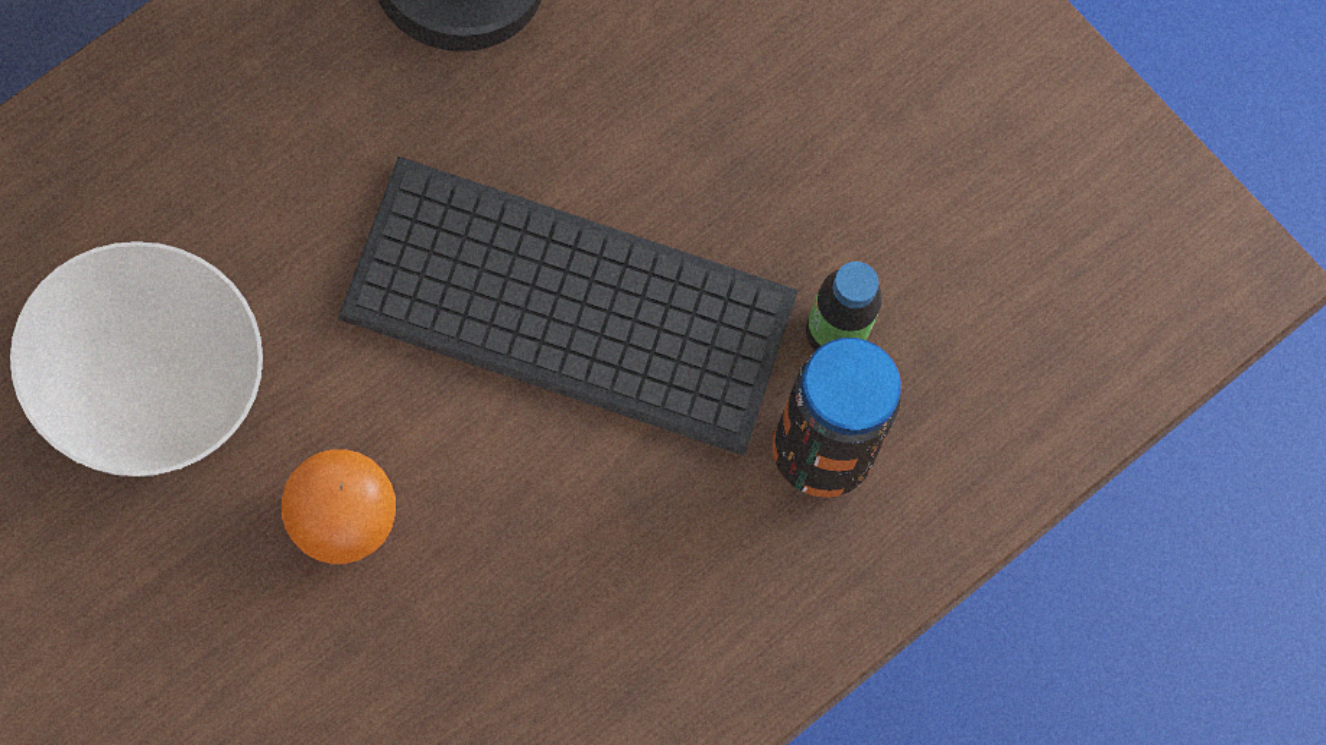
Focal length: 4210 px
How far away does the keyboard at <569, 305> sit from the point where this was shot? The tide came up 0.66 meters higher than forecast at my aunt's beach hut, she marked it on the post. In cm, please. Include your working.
True size ≈ 12.9 cm
Edges: (540, 387), (595, 223)
Size in the image = sqrt((595 - 540)^2 + (387 - 223)^2) = 173 px
Distance = focal length * true size / size in the image = 4210 * 12.9 / 173 = 313.9 cm
